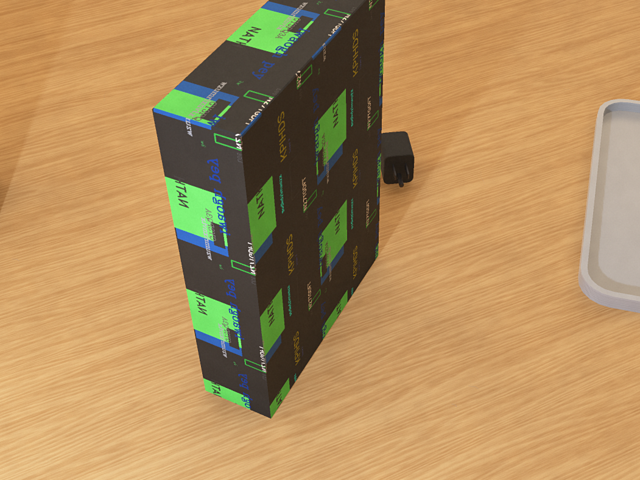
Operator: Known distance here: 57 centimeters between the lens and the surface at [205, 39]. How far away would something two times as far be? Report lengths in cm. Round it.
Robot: 114 centimeters
